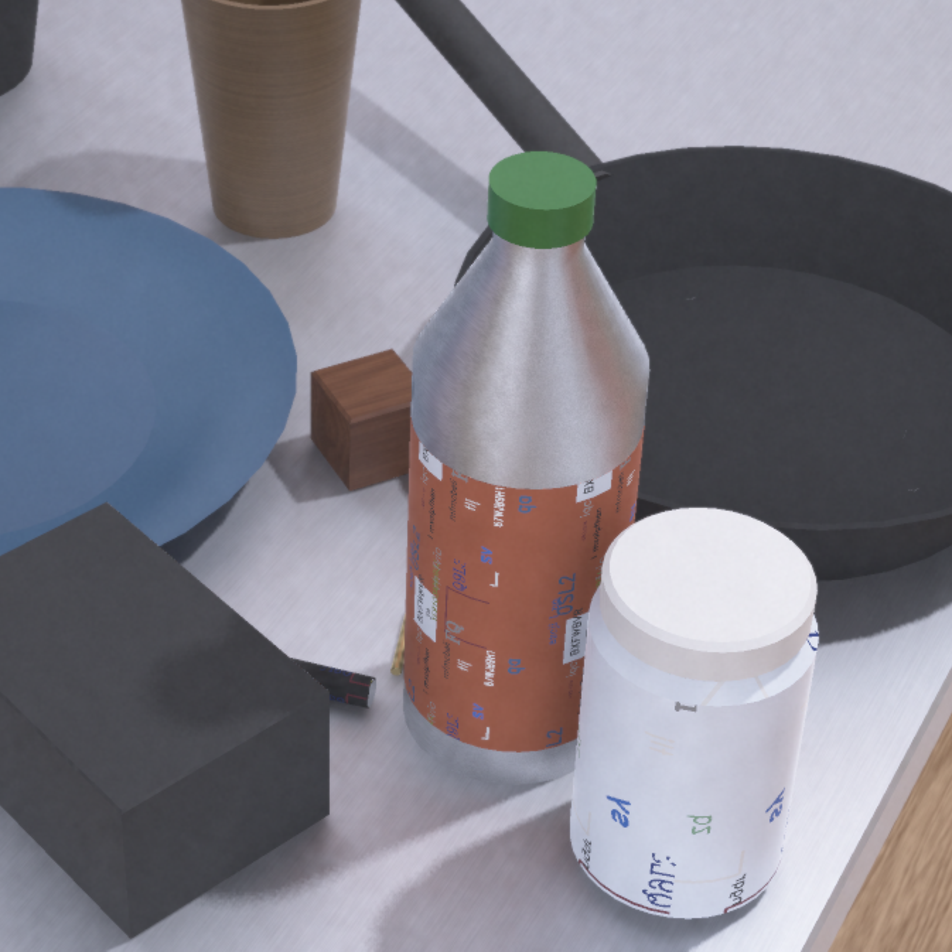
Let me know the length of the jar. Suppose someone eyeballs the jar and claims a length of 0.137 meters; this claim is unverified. About 0.124 meters.
